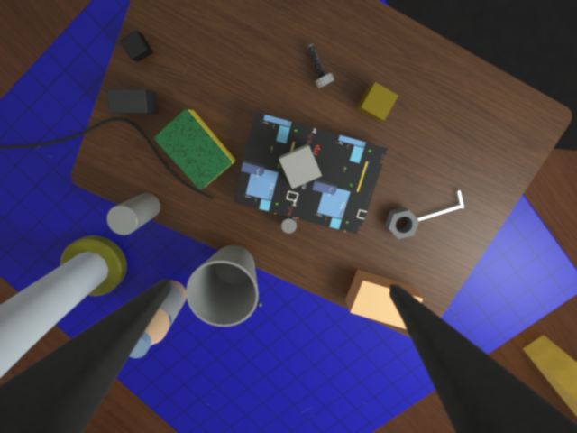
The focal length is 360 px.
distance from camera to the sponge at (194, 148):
474 millimetres
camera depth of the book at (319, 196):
496 millimetres
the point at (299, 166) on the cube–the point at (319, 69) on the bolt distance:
135 millimetres
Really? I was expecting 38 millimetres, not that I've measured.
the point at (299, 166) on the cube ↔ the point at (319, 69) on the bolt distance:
135 millimetres
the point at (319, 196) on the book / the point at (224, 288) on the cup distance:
198 millimetres
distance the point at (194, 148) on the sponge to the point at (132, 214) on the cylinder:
114 millimetres
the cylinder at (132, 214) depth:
447 millimetres
